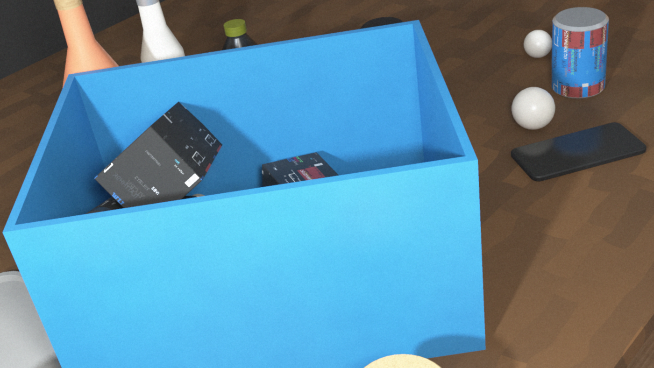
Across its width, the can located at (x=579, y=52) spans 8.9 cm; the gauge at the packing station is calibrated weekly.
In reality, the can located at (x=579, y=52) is 8.9 cm wide.
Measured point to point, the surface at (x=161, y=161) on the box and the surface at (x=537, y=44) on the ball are 85.7 cm apart.
